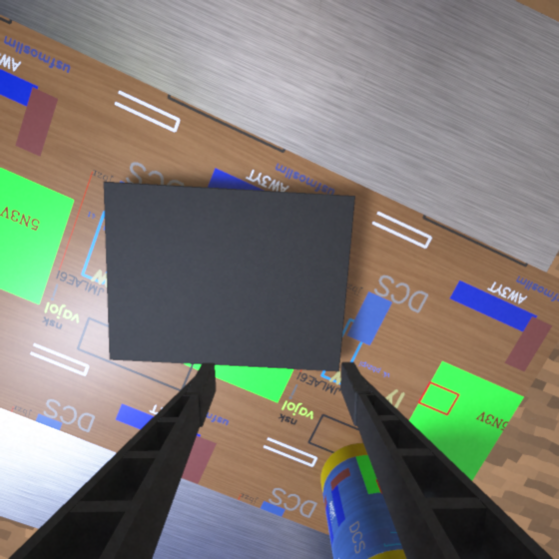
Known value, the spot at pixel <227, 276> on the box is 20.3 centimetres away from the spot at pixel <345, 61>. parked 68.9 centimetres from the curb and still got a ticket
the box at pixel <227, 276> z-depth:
25.9 centimetres
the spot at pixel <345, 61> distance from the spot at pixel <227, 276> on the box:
20.3 centimetres
